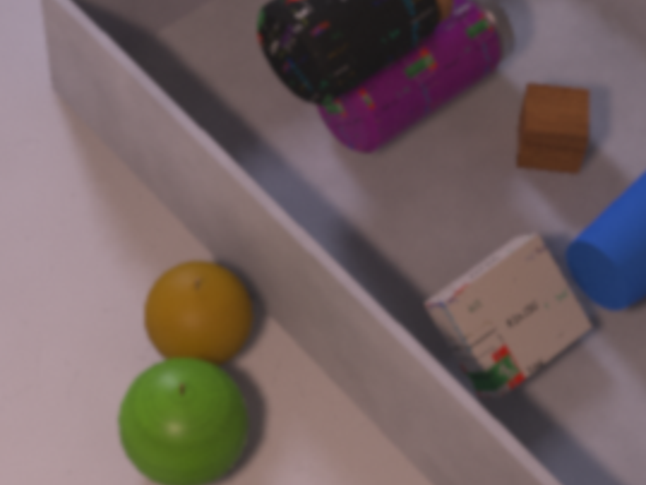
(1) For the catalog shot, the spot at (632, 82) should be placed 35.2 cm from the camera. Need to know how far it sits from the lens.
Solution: roughly 128.5 cm
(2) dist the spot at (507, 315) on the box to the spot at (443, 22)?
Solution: roughly 24.2 cm
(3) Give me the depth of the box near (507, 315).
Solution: roughly 110.4 cm
